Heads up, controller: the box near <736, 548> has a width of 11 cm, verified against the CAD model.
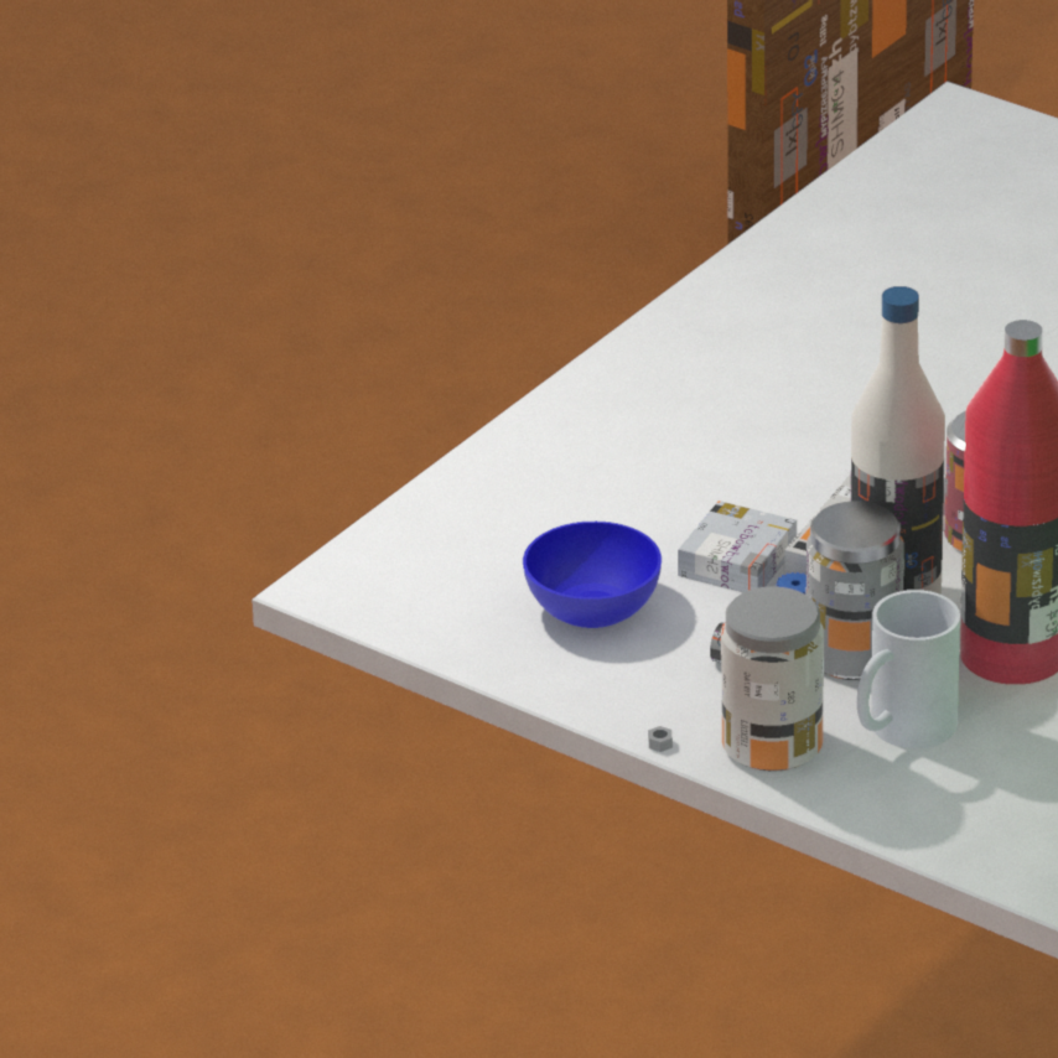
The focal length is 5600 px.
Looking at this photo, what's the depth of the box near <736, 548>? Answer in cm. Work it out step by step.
Physical size = 11.0 cm (your figure)
Endpoints: (689, 536), (783, 559)
Apparent size = √((783 − 689)² + (559 − 536)²) = 97 px
Depth = focal length × physical size / apparent size = 5600 × 11.0 / 97 = 635.1 cm
